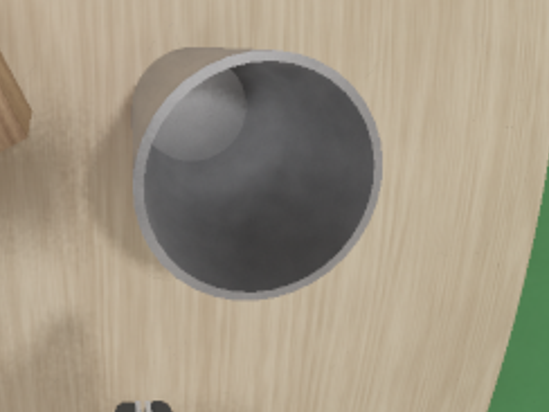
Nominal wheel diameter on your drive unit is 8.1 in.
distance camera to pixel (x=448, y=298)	14.6 in
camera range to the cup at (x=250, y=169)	10.6 in
